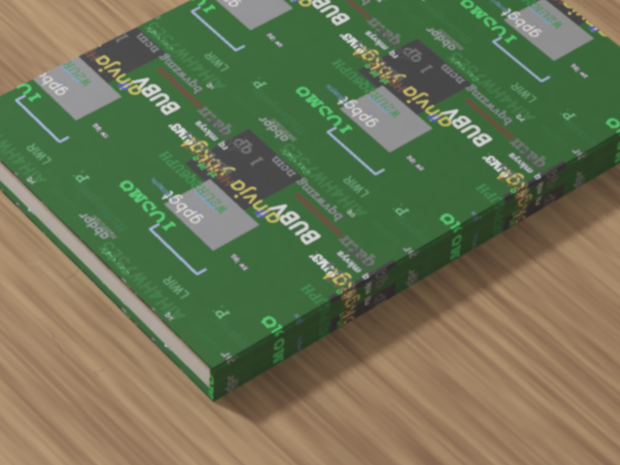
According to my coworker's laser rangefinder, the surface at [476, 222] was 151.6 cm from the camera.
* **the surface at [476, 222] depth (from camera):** 151.6 cm
